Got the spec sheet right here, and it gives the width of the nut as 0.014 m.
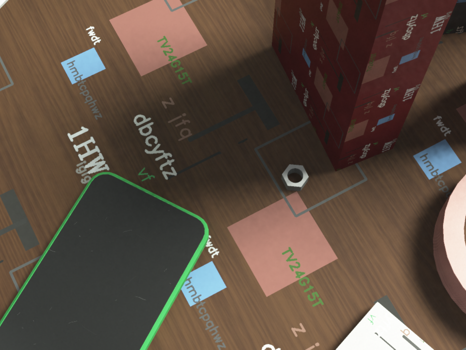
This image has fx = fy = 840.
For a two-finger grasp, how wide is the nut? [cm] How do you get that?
Real size ~ 1.4 cm, as given
Answer: 1.4 cm
